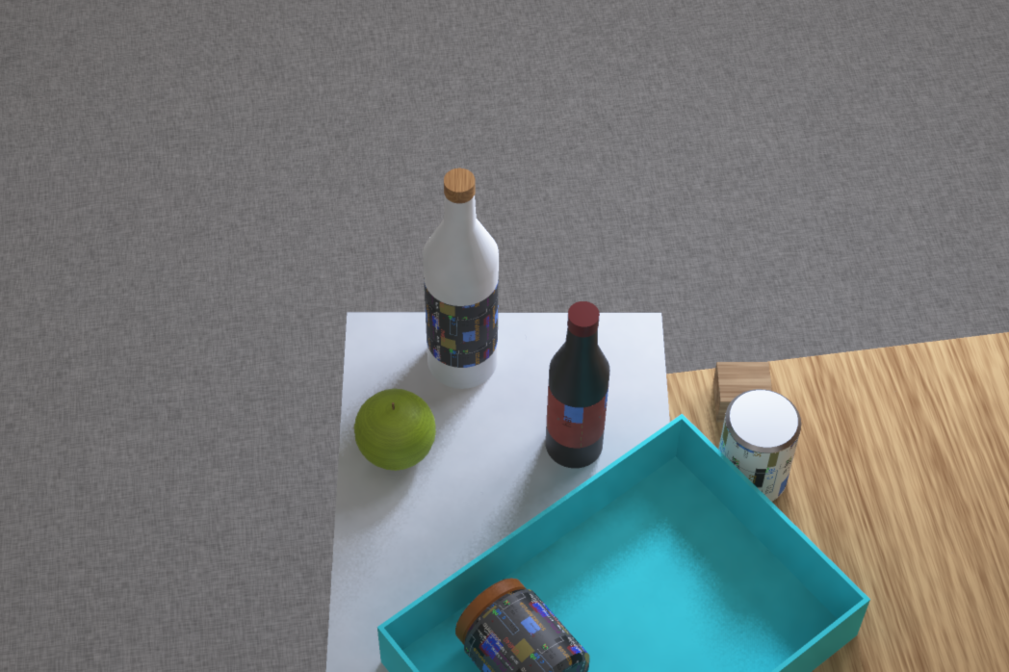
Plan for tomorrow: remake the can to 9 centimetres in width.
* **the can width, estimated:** 7 centimetres
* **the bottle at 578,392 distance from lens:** 173 centimetres
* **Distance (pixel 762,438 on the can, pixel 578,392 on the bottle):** 18 centimetres
